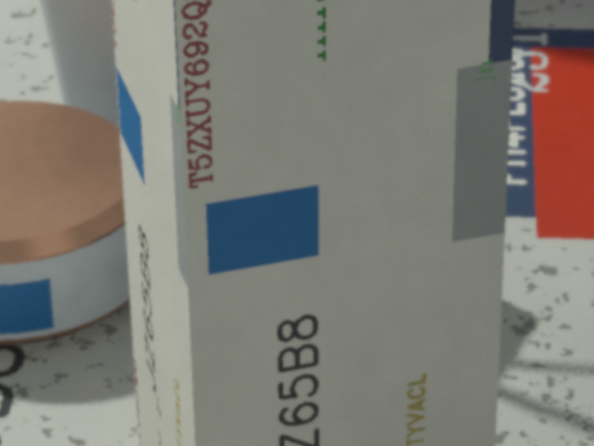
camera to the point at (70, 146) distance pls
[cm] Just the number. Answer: 68
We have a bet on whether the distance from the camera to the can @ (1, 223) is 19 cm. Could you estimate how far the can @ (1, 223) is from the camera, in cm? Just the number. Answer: 64
